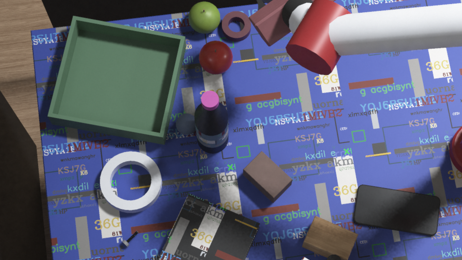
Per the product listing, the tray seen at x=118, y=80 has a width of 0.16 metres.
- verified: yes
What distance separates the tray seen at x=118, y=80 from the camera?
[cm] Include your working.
Real span ~ 16.0 cm (from the question)
Opposite edges: (59, 69), (176, 91)
Span in the image = sqrt((176 - 59)**2 + (91 - 69)**2) = 119 px
Focal length ~ 1030 px
Distance = focal length * real span / span in the image = 1030 * 16.0 / 119 = 138.5 cm
